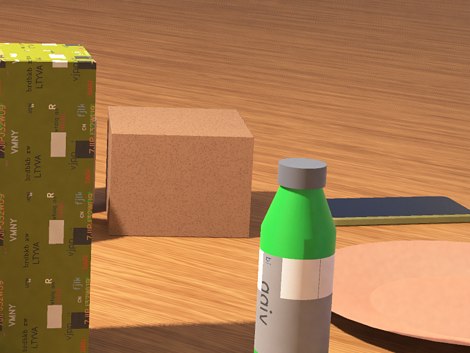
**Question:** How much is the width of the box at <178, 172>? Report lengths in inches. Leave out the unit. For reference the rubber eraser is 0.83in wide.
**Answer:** 5

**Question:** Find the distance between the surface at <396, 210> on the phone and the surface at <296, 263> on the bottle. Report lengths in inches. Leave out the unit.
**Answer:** 17

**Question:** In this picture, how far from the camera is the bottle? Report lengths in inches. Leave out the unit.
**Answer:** 34

